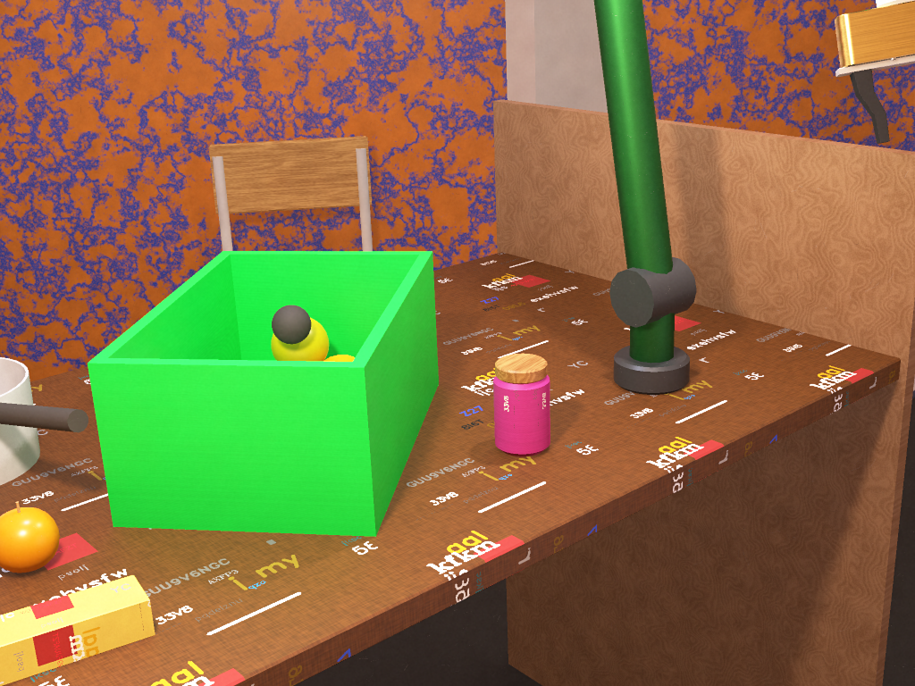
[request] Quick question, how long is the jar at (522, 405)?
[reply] 0.11 meters
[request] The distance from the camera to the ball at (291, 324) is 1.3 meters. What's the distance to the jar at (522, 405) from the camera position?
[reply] 1.23 meters
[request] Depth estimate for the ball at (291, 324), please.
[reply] 1.3 meters
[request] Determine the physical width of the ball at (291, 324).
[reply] 0.04 meters
